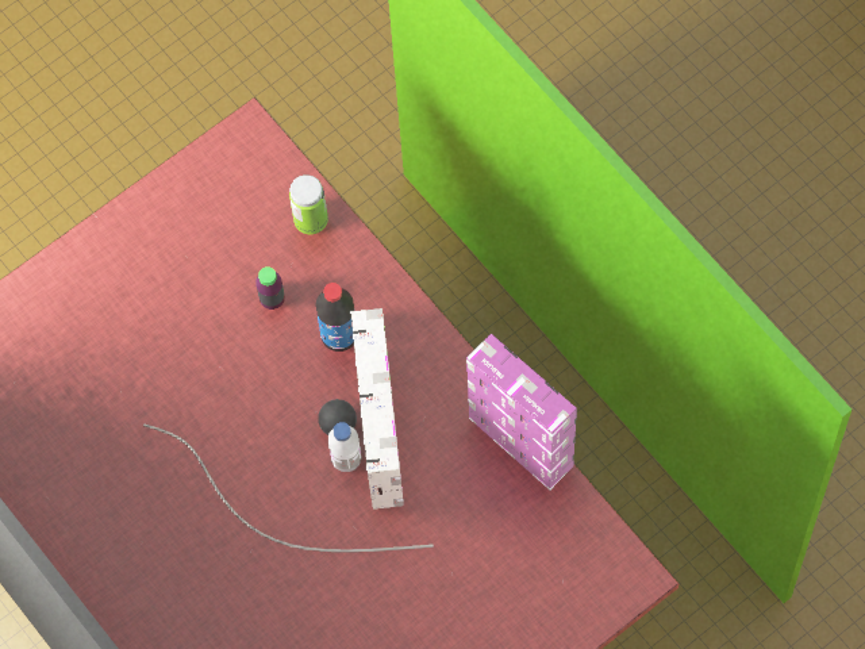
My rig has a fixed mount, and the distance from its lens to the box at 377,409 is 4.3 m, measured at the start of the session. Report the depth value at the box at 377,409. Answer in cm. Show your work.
Distance ~ 430.0 cm (from the question)
Answer: 430.0 cm
